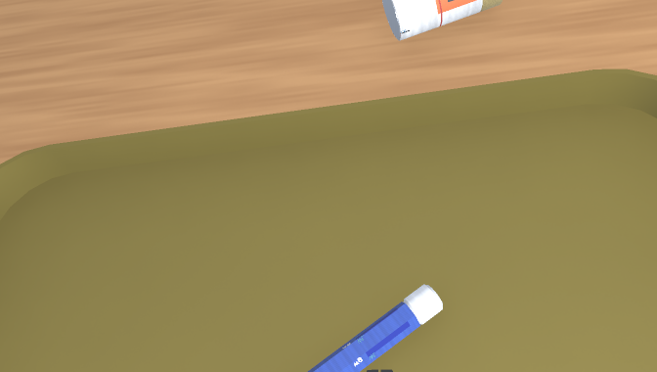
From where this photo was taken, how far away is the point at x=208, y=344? 22 cm
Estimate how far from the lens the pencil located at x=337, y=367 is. 19.7 cm
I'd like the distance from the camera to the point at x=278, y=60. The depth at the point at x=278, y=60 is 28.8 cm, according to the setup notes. 28.8 cm
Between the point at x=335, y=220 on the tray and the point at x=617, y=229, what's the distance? 10.6 cm
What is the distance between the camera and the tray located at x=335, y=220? 23.6 cm
